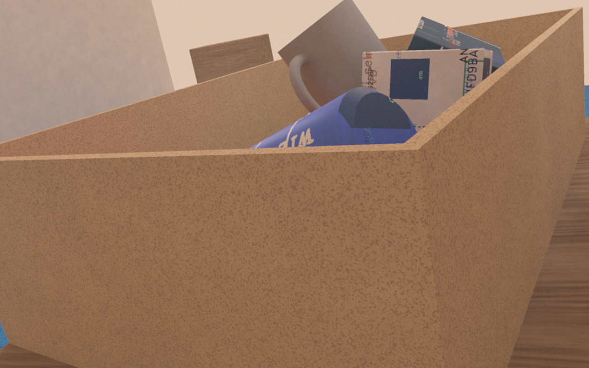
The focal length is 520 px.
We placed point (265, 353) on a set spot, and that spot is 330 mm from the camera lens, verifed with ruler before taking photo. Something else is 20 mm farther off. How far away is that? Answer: Going by the figure you gave, it's 350 mm.
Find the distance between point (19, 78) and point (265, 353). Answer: Measured point to point, point (19, 78) and point (265, 353) are 4983 mm apart.
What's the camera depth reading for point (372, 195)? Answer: Measured from the camera, point (372, 195) is 246 mm away.
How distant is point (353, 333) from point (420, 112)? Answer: Measured point to point, point (420, 112) and point (353, 333) are 239 mm apart.
